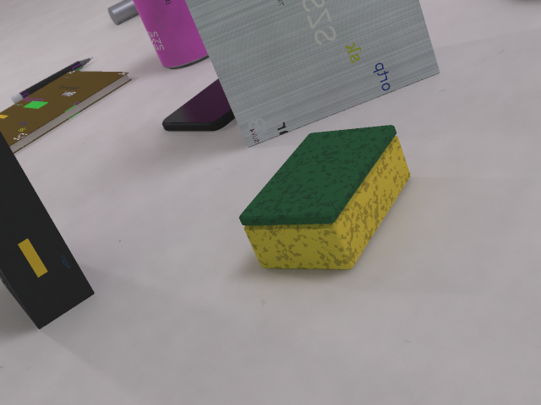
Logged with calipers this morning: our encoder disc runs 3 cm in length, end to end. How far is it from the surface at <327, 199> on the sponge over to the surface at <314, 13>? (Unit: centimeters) 19.6 cm
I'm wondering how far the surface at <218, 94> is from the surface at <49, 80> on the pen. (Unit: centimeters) 36.1 cm
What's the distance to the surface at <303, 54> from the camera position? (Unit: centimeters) 56.6 cm
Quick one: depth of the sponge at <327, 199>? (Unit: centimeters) 40.7 cm
